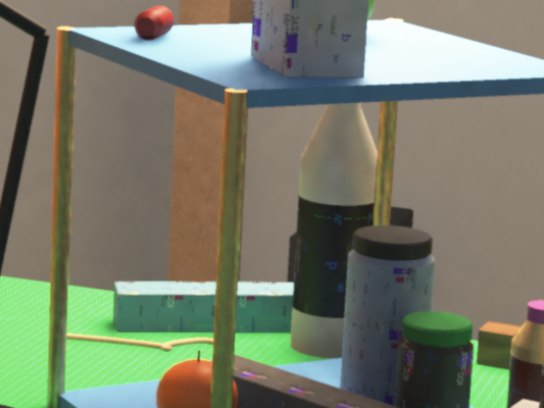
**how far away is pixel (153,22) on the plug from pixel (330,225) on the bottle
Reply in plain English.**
They're about 36 cm apart.

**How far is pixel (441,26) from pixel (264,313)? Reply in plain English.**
308 cm

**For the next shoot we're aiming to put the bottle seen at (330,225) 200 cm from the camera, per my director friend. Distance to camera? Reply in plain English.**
About 192 cm.

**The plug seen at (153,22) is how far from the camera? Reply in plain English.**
Roughly 165 cm from the viewpoint.

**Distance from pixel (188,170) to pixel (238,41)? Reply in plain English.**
It's about 214 cm.

